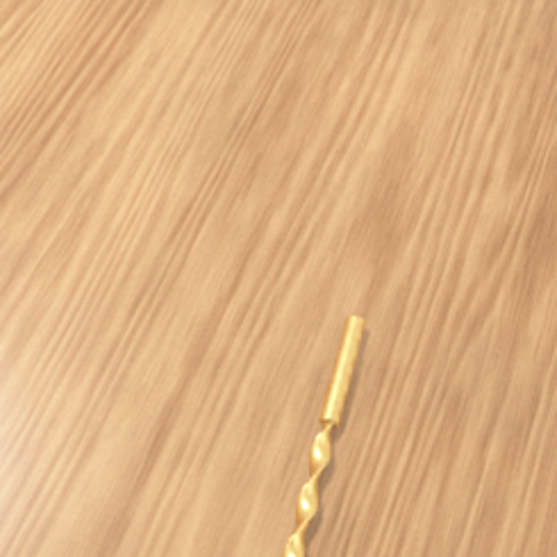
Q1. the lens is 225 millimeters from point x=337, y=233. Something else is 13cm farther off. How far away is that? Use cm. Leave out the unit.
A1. 35.5

